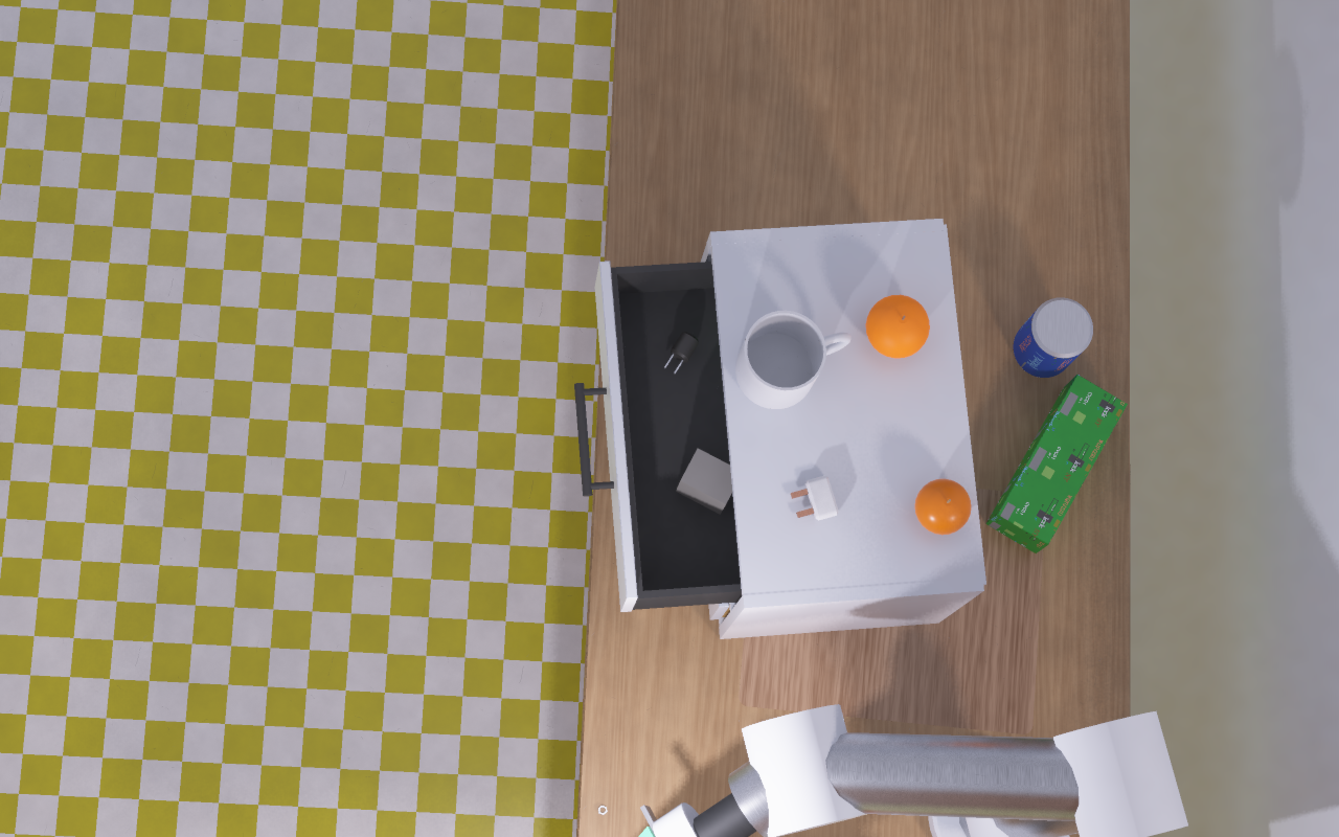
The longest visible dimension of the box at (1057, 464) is 0.21 m.
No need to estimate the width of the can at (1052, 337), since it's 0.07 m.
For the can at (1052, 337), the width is 0.07 m.
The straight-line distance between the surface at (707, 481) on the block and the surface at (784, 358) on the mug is 0.16 m.
